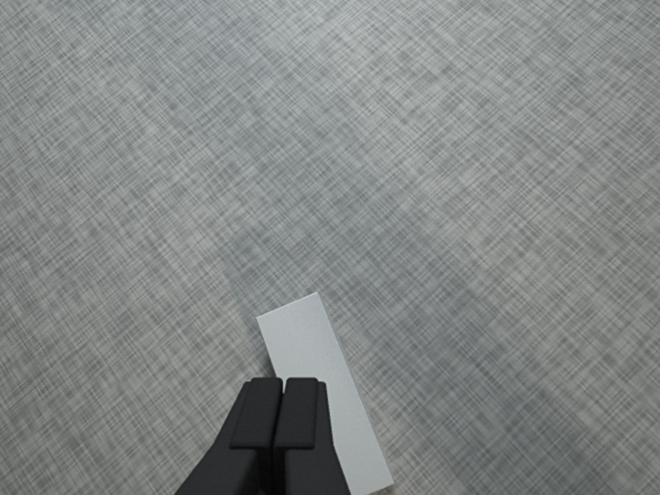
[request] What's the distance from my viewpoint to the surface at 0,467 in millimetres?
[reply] Approx. 244 mm.
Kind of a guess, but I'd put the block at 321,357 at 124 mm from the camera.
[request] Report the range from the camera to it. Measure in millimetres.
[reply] Approx. 216 mm.
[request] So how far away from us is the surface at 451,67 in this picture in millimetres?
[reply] Approx. 273 mm.
